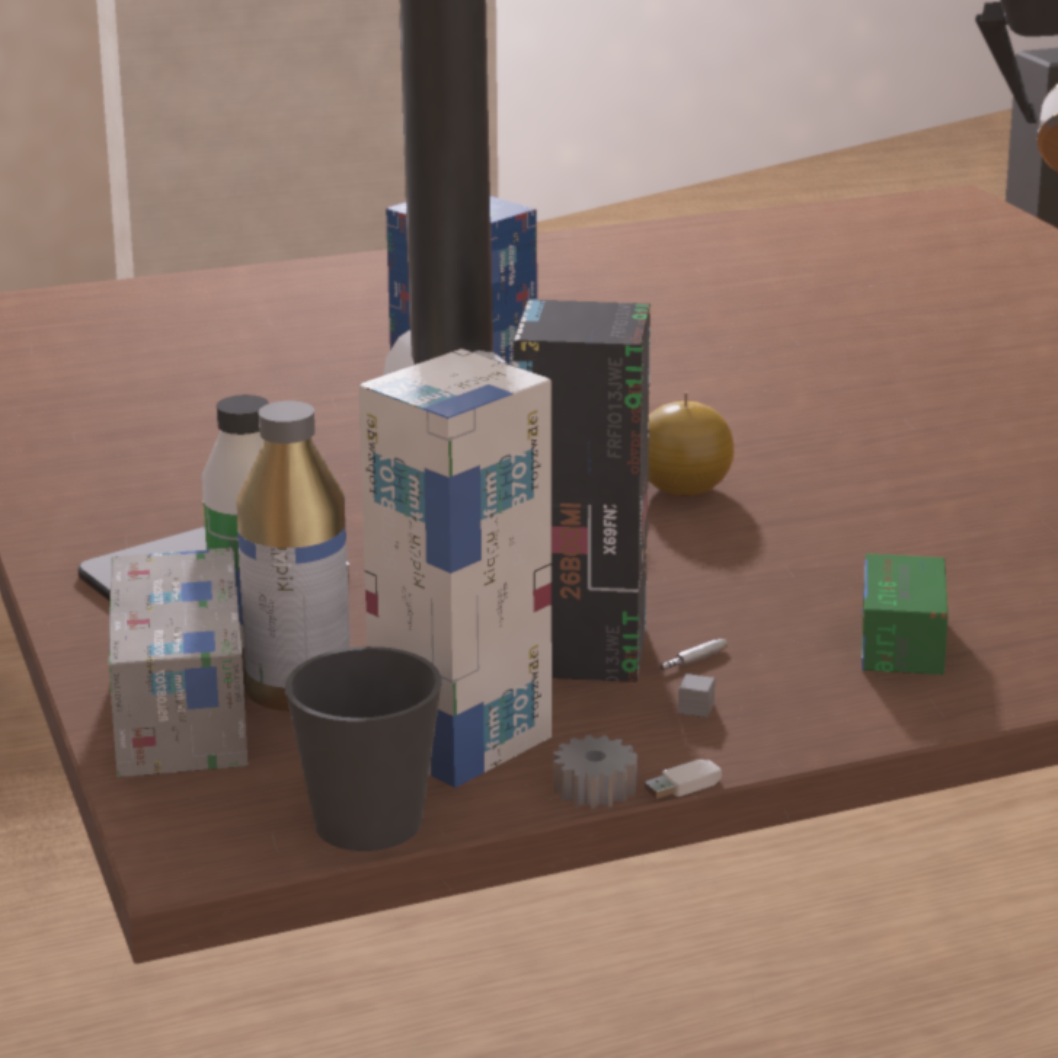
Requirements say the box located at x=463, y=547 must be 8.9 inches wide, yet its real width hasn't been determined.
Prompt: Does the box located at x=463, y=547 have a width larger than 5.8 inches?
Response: Nope.

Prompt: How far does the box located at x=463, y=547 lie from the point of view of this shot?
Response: Roughly 46.9 inches.

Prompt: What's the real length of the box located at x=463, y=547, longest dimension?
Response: Roughly 9 inches.

